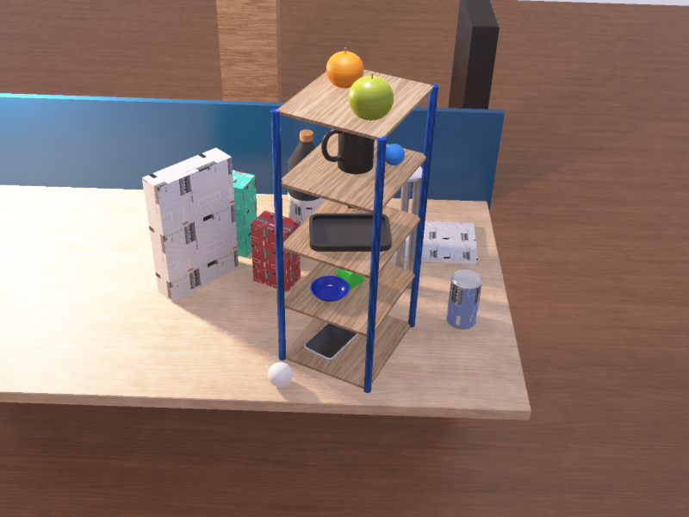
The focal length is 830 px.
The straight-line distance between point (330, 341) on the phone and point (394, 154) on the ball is 0.5 meters.
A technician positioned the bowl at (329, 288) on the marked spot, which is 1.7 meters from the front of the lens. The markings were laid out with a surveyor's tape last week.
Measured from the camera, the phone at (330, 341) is 1.8 meters away.
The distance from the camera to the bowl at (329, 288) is 1.7 meters.
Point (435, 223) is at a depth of 2.1 meters.
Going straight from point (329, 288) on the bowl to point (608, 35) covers 4.4 meters.
